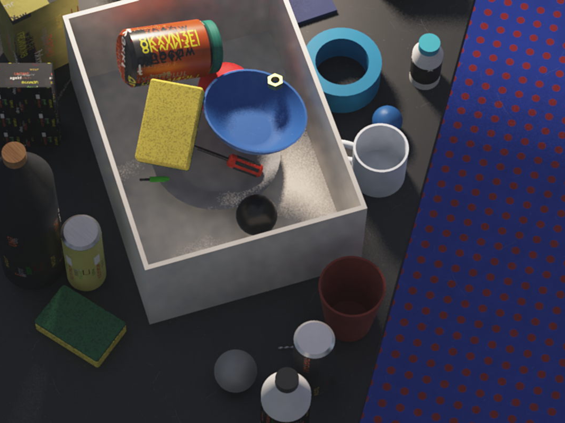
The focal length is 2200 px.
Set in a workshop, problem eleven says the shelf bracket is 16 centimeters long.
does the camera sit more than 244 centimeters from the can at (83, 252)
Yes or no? Yes.
